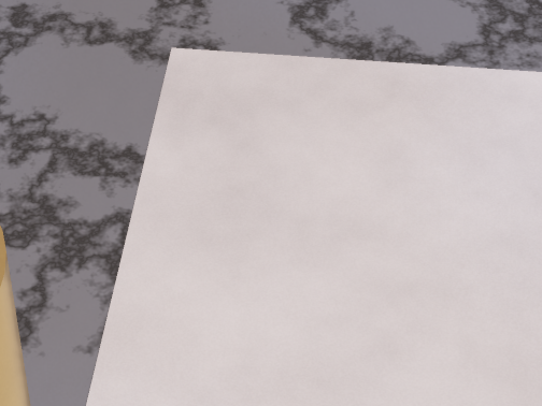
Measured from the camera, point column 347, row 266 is 50.3 cm away.
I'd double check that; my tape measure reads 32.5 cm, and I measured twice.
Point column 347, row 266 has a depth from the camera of 32.5 cm.
